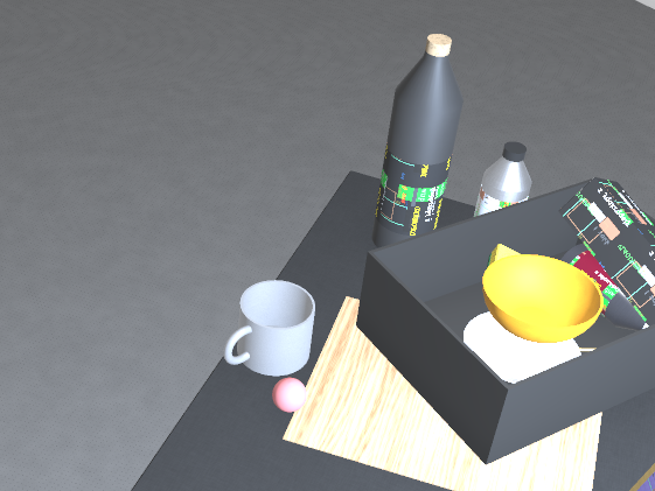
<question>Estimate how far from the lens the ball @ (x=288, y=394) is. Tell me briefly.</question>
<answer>About 1195 millimetres.</answer>
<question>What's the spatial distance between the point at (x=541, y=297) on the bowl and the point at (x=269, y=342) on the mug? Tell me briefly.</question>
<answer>That's roughly 340 millimetres.</answer>
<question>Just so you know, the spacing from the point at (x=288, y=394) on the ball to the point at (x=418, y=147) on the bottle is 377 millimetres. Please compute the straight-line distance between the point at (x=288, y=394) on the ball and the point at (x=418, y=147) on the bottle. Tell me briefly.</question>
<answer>You said it's 377 millimetres.</answer>
